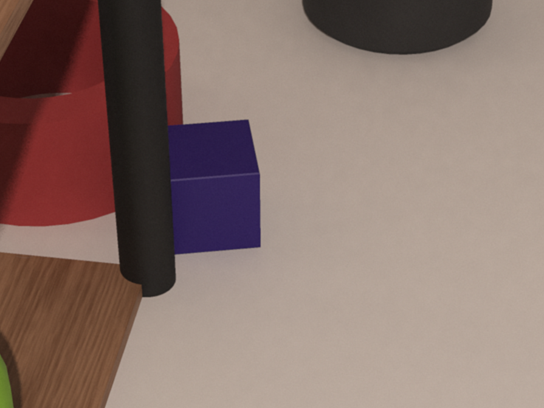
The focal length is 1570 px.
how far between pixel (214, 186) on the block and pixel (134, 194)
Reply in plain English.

~4 centimetres

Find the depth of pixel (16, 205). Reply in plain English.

Roughly 59.8 centimetres from the viewpoint.

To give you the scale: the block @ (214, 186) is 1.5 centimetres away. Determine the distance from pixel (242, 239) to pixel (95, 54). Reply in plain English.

Just about 12.2 centimetres.

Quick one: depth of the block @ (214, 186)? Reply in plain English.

That 1.5 centimetres doesn't fit this picture. I'd estimate 57.3 centimetres.

